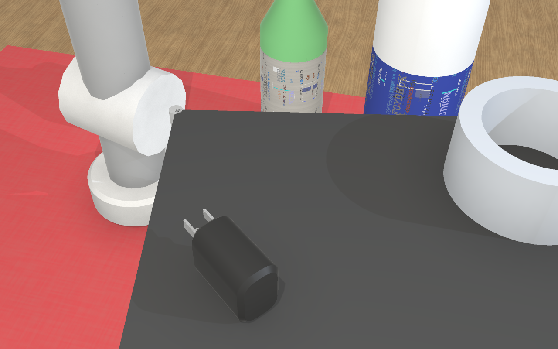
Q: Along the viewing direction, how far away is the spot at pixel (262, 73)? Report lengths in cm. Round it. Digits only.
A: 62
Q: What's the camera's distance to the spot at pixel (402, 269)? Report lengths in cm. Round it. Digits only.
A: 34
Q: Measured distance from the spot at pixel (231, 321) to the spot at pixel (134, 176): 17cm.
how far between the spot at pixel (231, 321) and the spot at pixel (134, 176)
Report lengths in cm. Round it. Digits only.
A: 17
